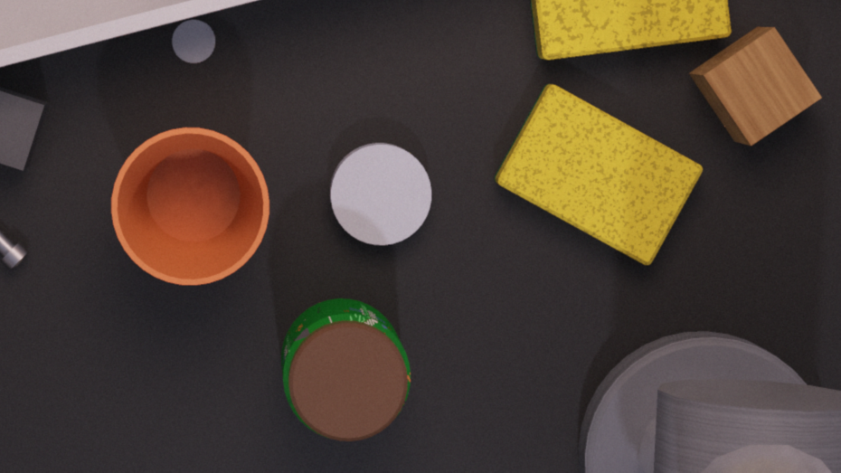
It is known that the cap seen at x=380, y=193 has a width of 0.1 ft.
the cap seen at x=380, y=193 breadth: 0.1 ft.
